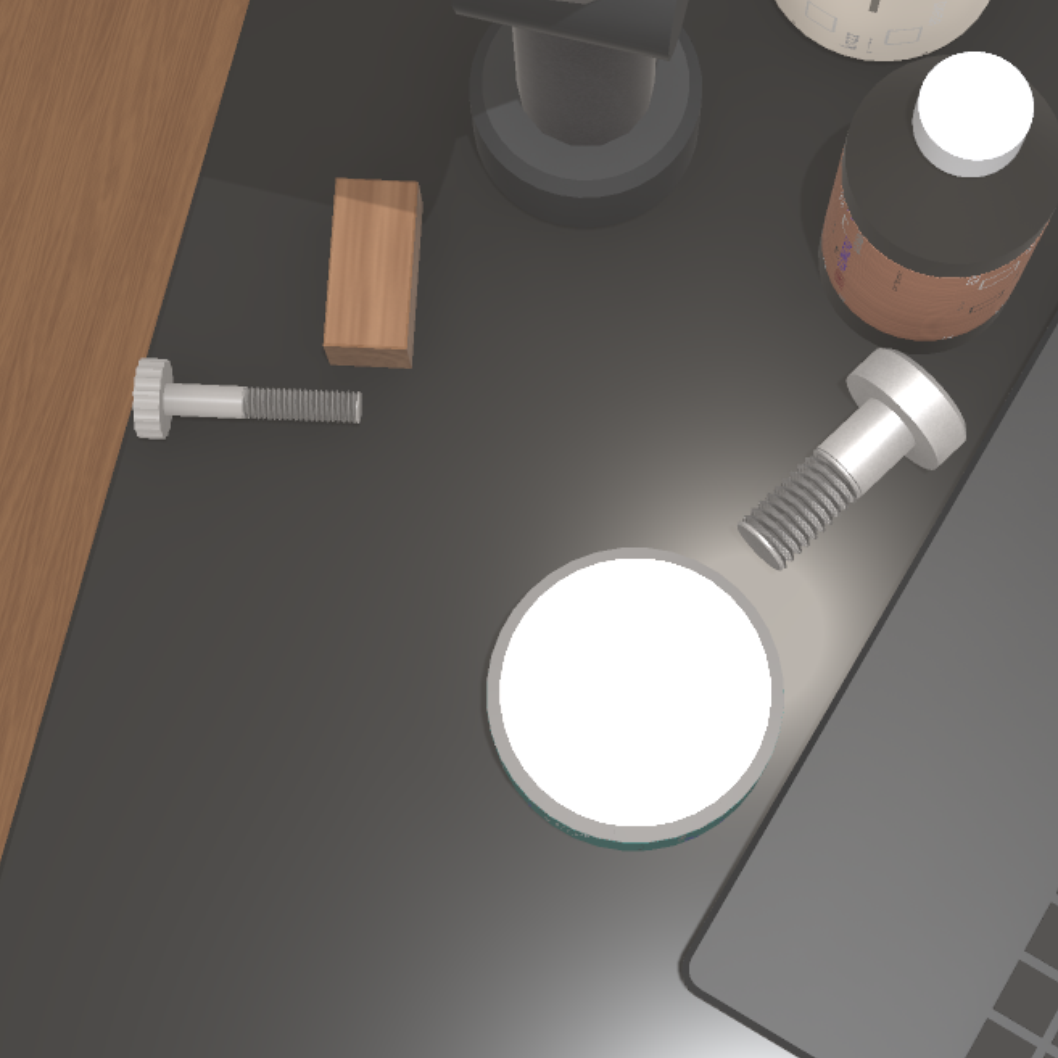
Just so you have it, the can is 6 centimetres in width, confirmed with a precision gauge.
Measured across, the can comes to 6 centimetres.
